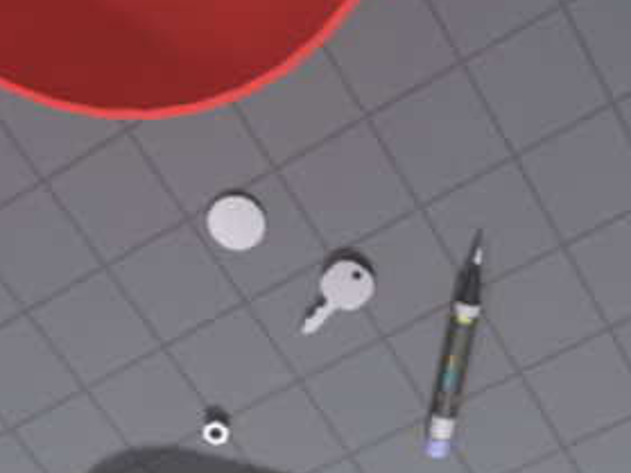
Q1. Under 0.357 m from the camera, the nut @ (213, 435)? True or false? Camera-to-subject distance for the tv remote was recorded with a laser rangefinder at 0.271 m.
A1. false

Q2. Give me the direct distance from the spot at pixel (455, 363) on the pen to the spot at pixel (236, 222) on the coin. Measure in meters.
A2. ~0.106 m

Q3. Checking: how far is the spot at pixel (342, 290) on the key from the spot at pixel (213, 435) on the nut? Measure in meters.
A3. ~0.091 m

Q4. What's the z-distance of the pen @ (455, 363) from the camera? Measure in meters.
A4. ~0.404 m

